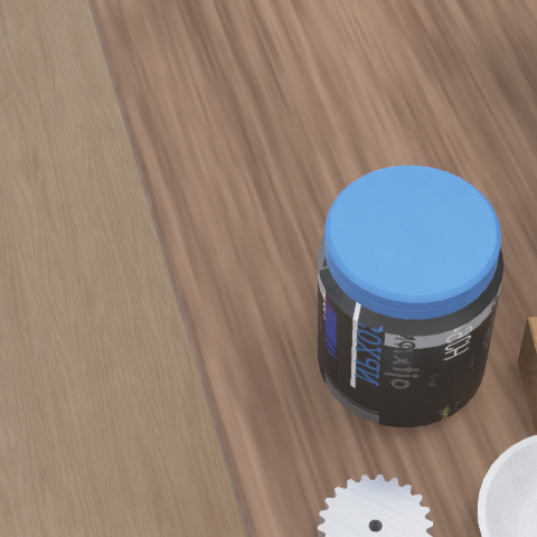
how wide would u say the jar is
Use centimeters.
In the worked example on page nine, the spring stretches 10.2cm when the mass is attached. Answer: That'd be about 7.2cm.
